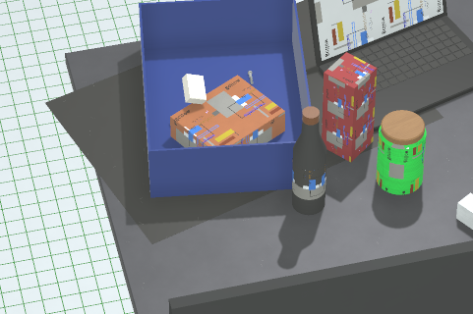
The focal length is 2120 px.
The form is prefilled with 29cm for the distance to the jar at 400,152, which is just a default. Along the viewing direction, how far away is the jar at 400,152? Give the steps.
True size ≈ 8.5 cm
Edge pixels: (377, 151), (424, 153)
Apparent size = √((424 - 377)² + (153 - 151)²) = 47 px
Distance = focal length · true size / apparent size = 2120 · 8.5 / 47 = 383.4 cm
